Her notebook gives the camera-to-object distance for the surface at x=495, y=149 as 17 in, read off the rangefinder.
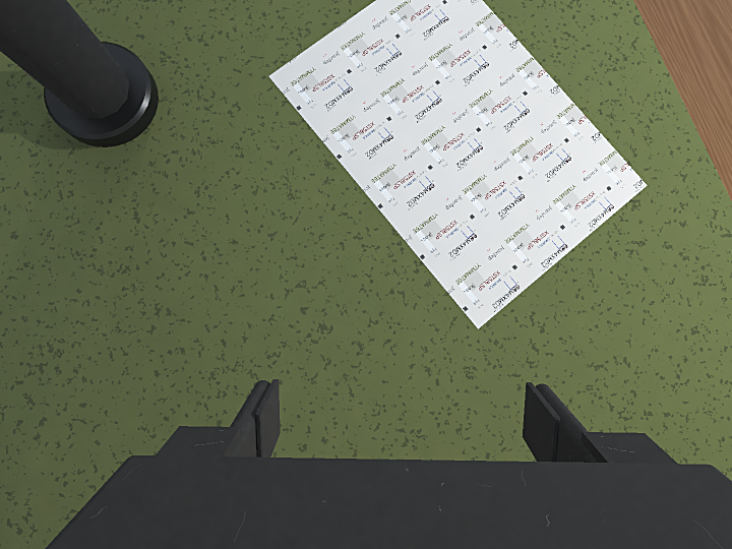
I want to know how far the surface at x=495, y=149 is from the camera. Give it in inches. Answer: 17 in.
